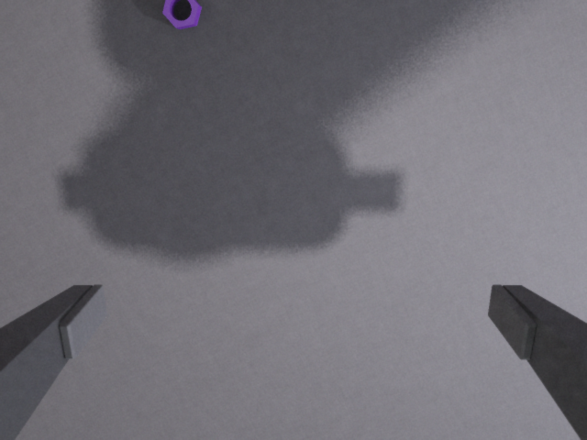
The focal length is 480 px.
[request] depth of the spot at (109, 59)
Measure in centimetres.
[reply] 20.3 centimetres
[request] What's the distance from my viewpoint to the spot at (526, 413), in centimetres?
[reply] 25 centimetres
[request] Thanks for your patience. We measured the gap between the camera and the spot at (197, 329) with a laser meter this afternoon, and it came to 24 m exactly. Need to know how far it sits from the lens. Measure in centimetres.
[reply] About 23.9 centimetres, going by the photo. Is 24 m a typo?
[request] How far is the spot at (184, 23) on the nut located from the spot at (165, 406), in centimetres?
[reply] 18.7 centimetres
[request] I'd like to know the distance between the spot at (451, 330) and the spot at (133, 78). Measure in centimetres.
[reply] 18.8 centimetres
